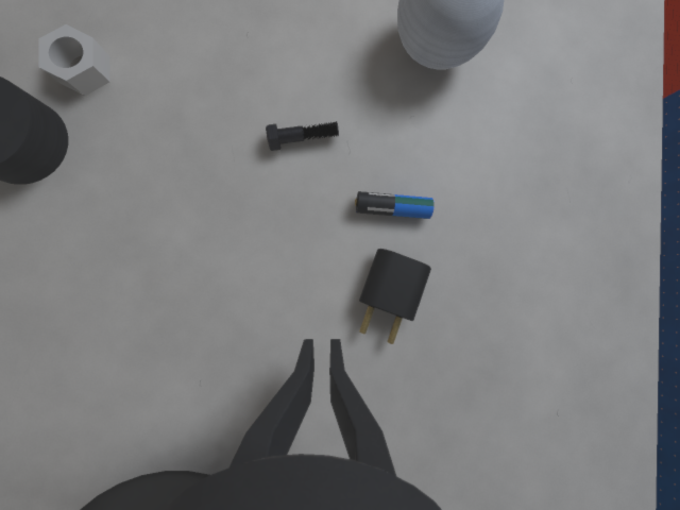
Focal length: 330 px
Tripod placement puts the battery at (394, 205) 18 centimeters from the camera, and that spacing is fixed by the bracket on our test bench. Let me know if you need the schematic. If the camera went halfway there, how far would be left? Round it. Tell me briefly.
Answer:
That comes to 9 centimeters.
